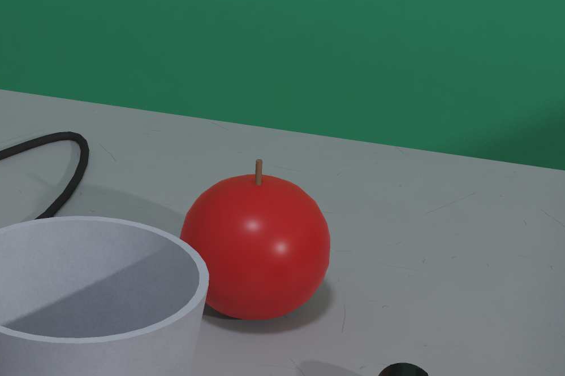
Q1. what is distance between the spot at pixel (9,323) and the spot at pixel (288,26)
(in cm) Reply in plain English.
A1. Just about 40.3 centimetres.

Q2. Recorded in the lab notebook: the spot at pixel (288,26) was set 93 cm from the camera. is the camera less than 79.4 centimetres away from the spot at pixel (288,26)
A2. No.

